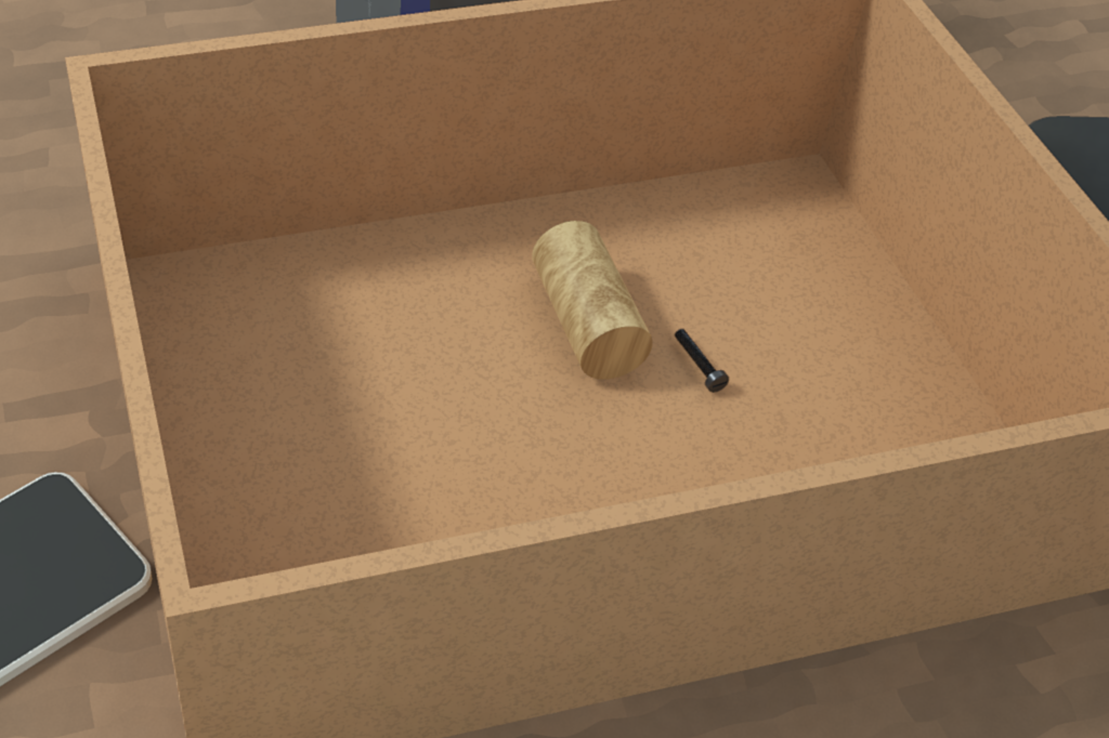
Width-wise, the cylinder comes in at 3cm.
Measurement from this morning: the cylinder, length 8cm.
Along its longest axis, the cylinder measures 8cm.
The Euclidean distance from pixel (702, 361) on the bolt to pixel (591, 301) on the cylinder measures 6cm.
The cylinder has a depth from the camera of 68cm.
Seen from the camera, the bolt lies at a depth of 69cm.
